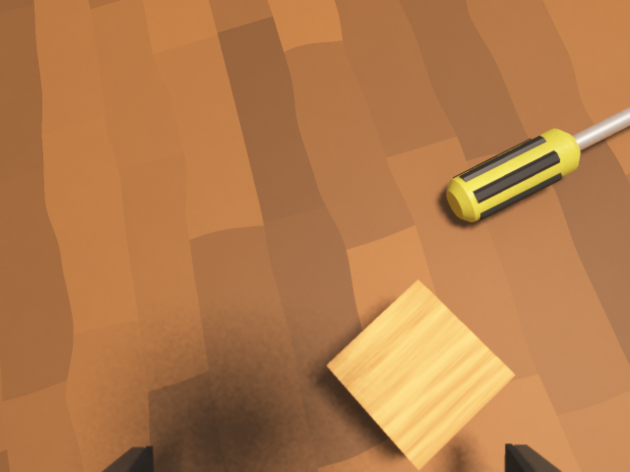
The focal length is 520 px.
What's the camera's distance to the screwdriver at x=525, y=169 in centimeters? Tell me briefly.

17.7 cm, roughly.

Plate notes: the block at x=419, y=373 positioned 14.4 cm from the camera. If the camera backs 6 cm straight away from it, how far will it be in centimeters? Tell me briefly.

That would be 20.4 cm.

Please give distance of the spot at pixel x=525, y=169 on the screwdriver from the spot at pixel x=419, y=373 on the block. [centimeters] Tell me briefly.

Straight line: 8.1 cm.

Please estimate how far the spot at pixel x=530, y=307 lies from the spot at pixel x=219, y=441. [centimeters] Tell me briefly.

I get 11.7 cm.

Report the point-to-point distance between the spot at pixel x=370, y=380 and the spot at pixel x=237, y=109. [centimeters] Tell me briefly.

12.9 cm

